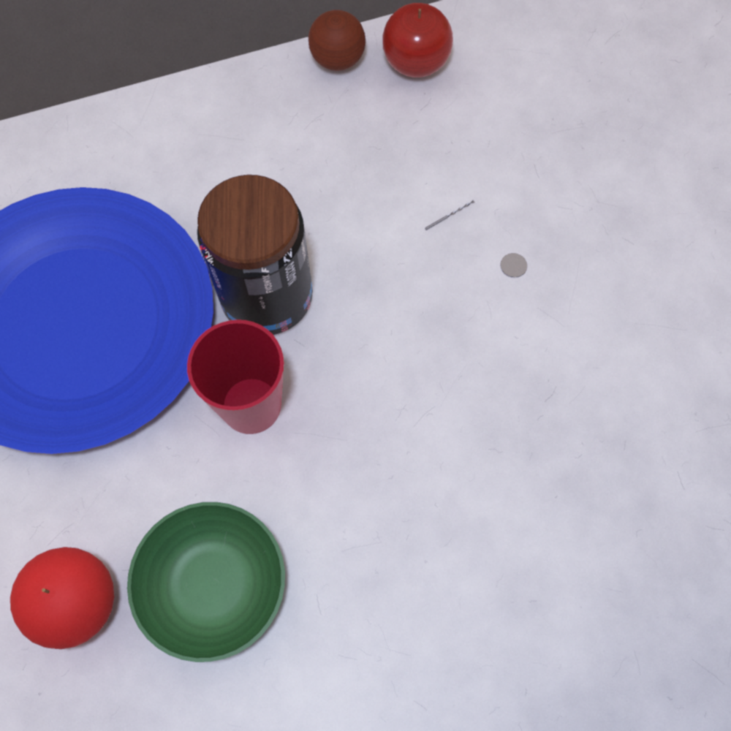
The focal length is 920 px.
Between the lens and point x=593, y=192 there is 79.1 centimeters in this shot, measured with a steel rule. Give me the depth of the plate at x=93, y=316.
It's 74.8 centimeters away.
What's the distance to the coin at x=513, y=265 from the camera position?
That's 76.5 centimeters.
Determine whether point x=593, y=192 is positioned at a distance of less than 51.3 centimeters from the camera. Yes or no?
No.
